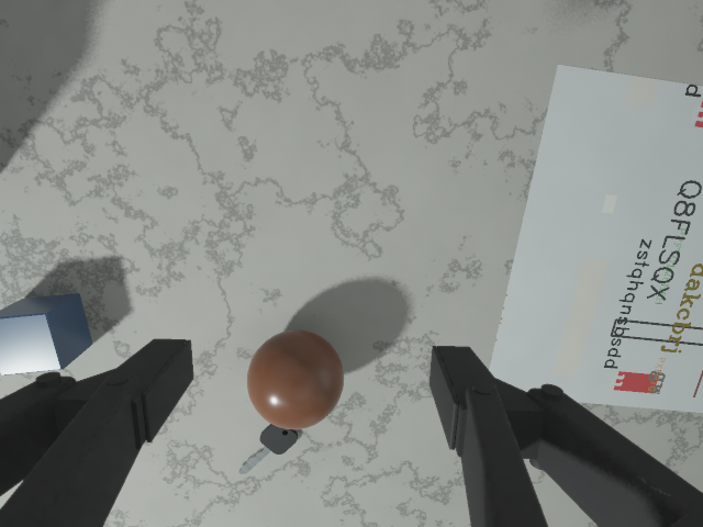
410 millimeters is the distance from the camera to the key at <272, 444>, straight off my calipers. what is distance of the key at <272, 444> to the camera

410 millimeters

